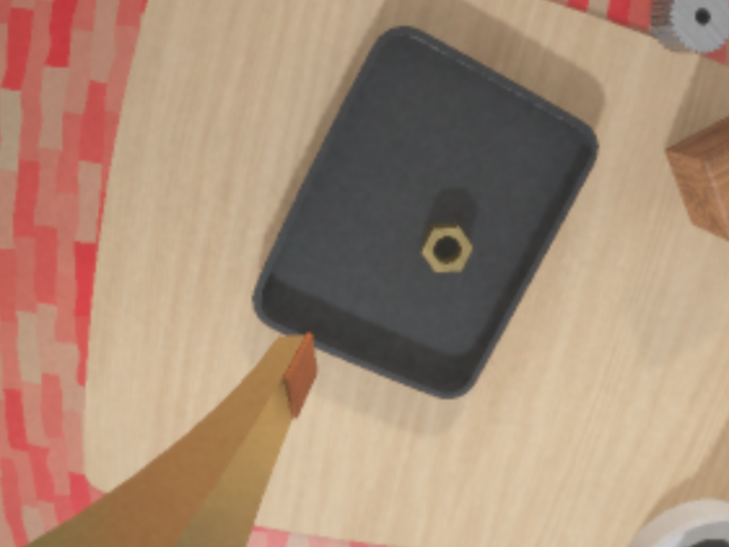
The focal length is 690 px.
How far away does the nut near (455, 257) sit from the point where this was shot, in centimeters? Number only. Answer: 29.9
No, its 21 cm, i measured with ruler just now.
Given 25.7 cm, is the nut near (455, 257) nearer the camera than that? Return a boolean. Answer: true
